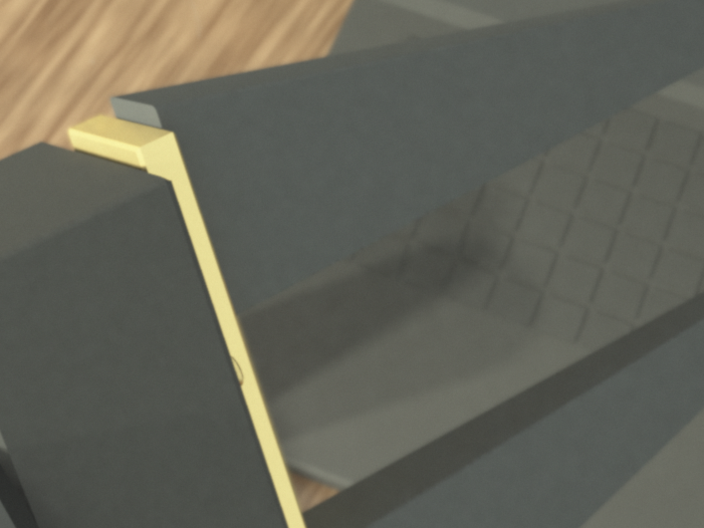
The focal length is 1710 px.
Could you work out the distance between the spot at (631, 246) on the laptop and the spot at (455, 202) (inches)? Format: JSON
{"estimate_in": 2.9}
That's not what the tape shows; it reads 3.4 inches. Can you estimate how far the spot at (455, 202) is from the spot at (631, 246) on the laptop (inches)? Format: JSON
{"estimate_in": 3.4}
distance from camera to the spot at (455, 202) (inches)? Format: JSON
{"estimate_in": 32.7}
